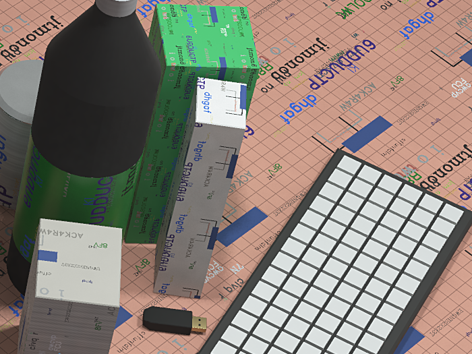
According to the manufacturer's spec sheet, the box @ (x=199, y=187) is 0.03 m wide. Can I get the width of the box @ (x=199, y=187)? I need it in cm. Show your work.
True size = 3.0 cm (given)
So the width is 3.0 cm.
